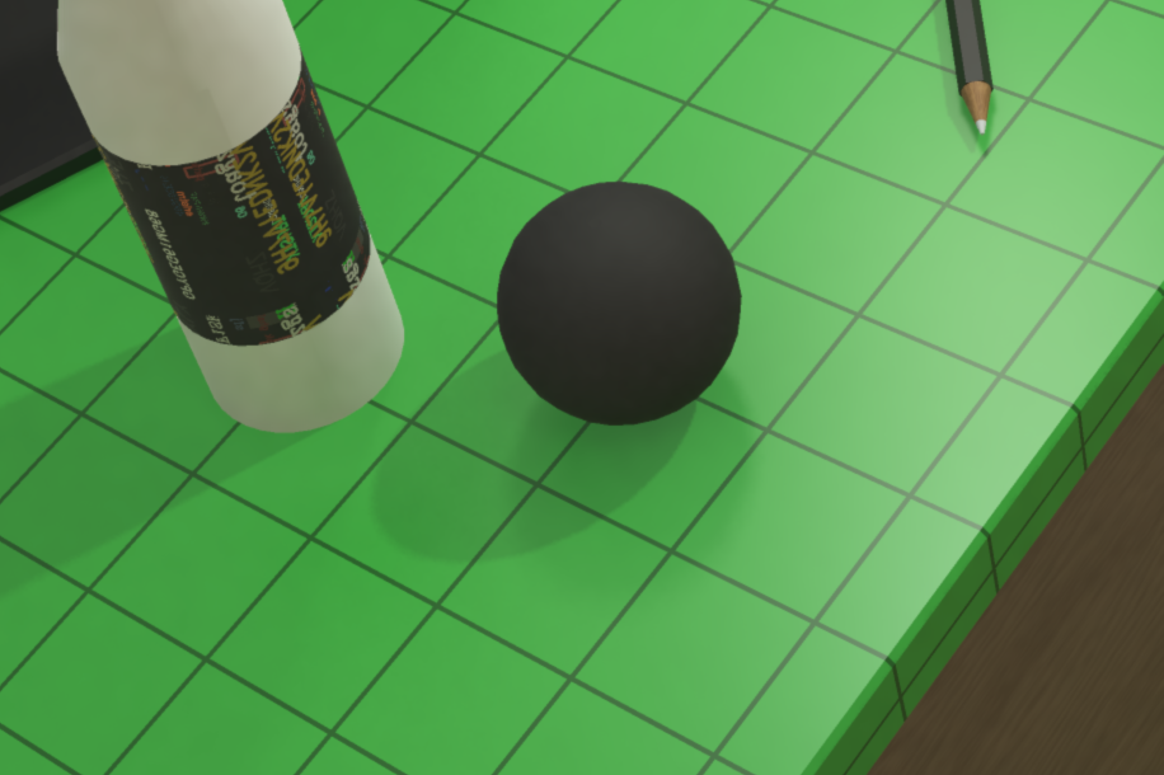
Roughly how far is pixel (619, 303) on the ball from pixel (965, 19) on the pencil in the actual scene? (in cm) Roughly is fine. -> ~17cm
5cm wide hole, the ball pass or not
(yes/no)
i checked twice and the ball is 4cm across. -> Yes
